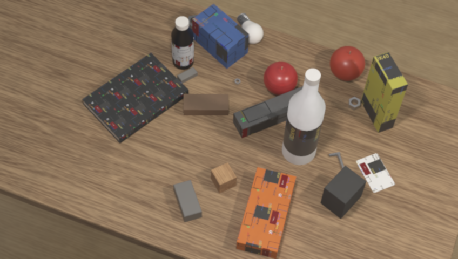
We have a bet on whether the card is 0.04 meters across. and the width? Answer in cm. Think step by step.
Depth ≈ 201.1 cm
Edge pixels: (365, 178), (385, 167)
Apparent size = √((385 - 365)² + (178 - 167)²) = 23 px
Focal length ≈ 910 px
Real size = depth · apparent size / focal length = 201.1 · 23 / 910 = 5.1 cm
